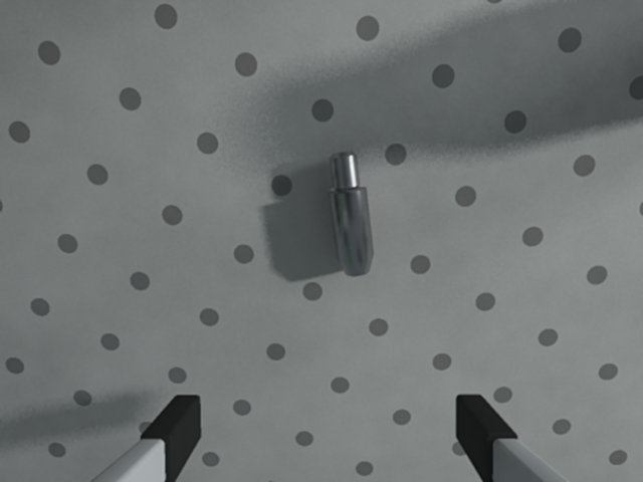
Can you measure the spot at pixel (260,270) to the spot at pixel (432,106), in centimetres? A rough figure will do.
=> 9
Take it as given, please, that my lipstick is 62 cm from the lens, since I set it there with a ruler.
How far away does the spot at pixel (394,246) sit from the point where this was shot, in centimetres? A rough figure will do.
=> 17
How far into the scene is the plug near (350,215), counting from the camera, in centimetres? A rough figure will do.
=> 15
